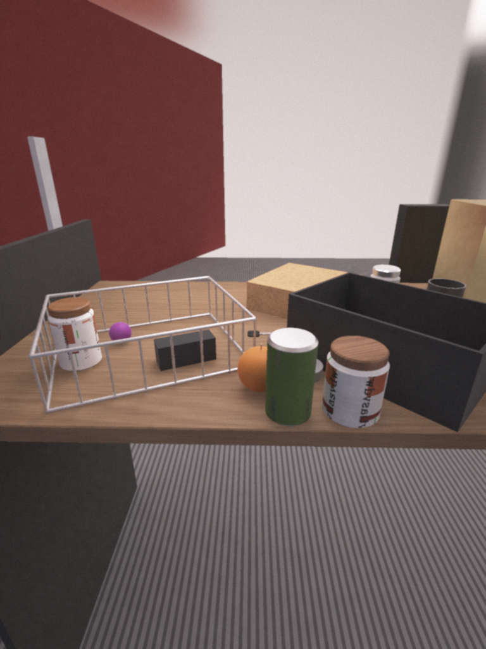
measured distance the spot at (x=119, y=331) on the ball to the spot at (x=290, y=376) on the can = 385 millimetres
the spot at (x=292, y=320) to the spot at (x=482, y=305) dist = 311 millimetres
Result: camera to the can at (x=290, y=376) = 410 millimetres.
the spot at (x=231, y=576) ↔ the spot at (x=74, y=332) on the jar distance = 953 millimetres
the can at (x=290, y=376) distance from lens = 410 millimetres
